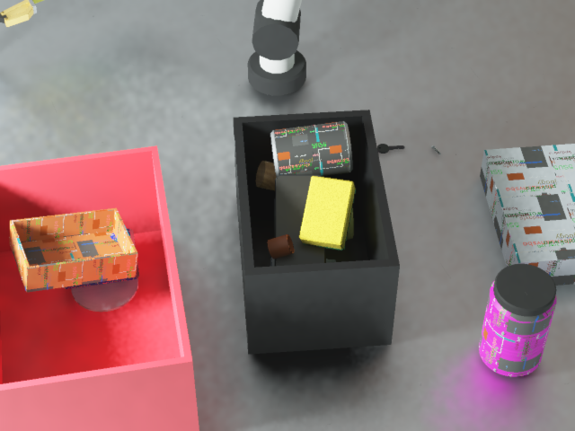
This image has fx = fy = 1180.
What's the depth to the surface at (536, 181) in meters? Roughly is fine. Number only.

1.8

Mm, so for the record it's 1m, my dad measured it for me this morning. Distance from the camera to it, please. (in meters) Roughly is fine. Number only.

1

